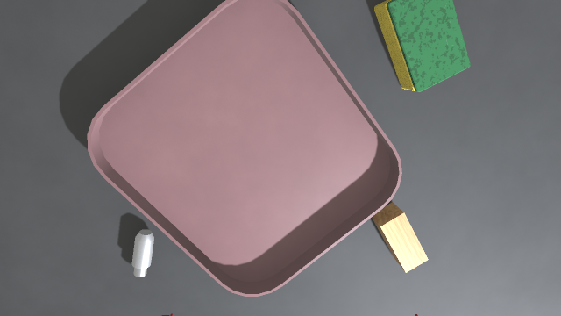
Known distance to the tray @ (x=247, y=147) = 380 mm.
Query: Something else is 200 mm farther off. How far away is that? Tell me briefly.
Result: That would be 580 mm.
